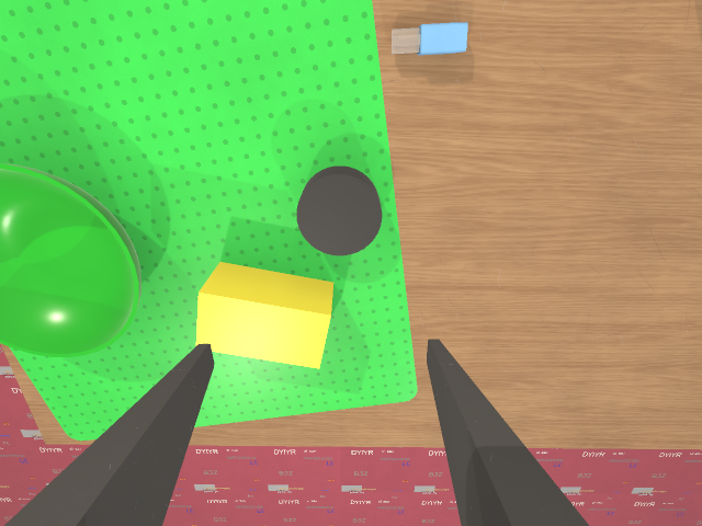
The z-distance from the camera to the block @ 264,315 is 250 mm.
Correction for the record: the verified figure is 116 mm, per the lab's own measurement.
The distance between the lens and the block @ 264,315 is 116 mm.
